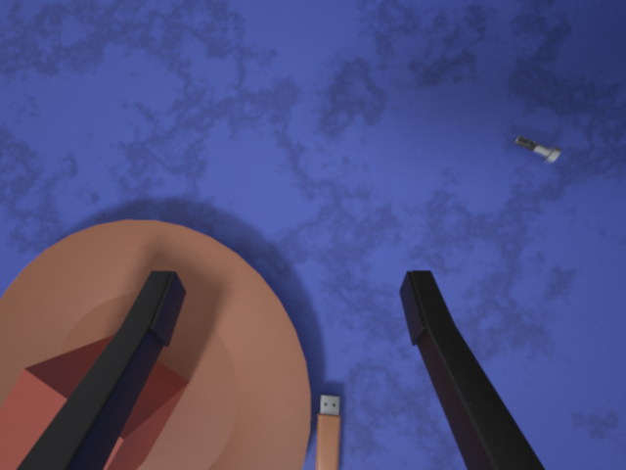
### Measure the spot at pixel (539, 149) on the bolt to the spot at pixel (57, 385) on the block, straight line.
30.2 cm

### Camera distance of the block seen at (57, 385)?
15.3 cm

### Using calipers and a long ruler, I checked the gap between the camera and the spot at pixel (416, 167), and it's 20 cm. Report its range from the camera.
20 cm

